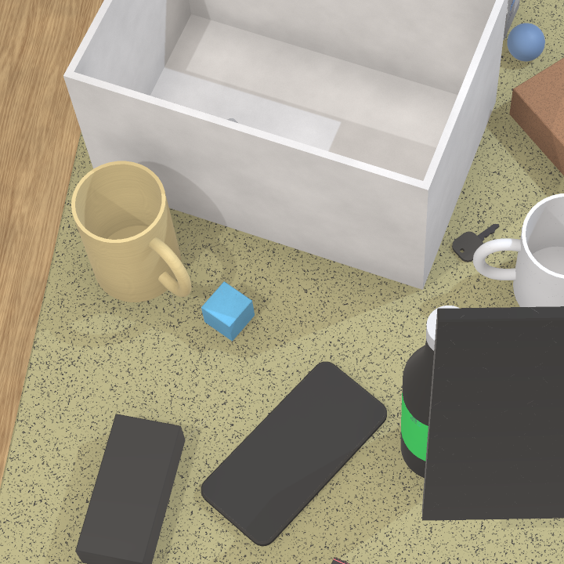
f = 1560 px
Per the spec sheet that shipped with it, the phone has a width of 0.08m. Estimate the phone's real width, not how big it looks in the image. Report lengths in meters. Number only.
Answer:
0.08
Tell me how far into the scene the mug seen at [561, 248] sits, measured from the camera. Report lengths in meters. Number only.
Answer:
1.46
